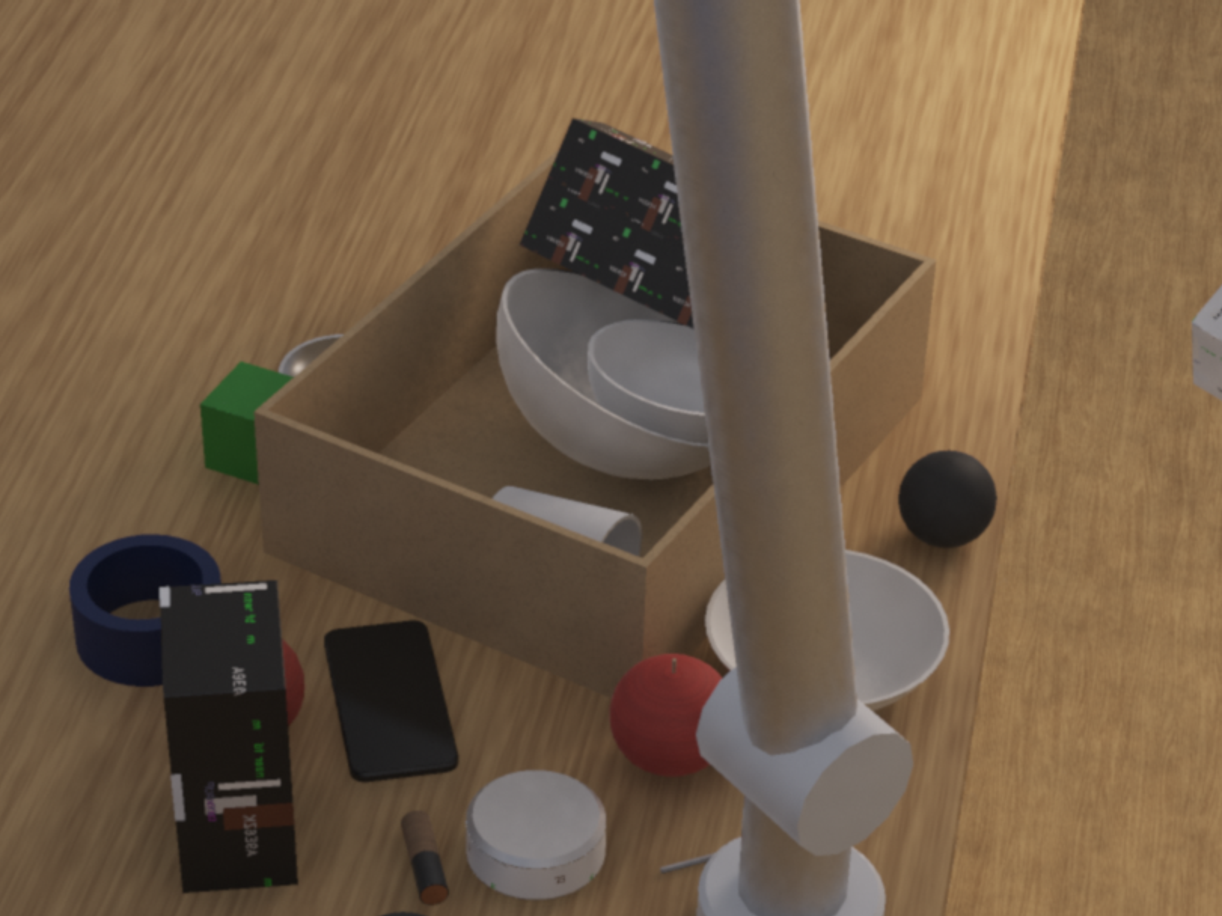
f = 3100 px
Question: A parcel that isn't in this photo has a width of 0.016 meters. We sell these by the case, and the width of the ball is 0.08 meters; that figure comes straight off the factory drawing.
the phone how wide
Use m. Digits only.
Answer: 0.08

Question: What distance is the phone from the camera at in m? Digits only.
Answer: 2.45

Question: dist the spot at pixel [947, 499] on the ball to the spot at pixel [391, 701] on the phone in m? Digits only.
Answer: 0.49

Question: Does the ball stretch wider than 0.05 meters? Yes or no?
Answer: Yes.

